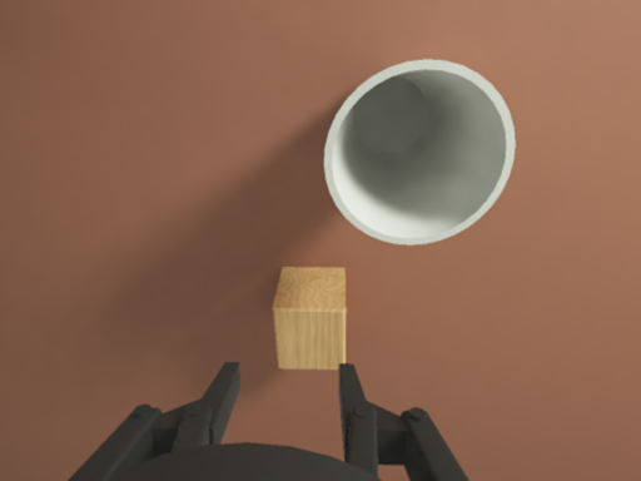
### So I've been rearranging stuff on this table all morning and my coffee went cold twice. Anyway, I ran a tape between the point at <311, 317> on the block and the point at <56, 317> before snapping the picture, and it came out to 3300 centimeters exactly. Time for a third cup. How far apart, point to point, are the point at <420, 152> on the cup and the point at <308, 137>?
6.7 centimeters

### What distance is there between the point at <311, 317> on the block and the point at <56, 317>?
3300 centimeters can't be right. It looks like about 21.9 centimeters.

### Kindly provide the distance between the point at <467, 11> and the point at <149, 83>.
18.1 centimeters

